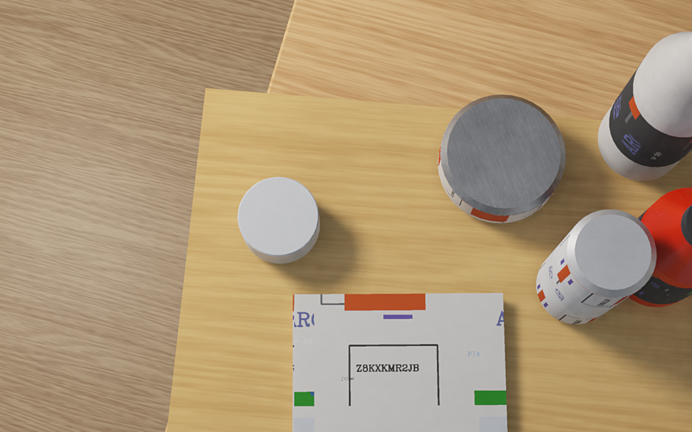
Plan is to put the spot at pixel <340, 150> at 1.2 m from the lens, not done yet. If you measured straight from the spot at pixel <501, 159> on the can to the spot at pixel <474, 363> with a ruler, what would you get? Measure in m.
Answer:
0.14 m.
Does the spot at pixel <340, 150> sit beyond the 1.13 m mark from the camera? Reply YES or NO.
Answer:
NO.
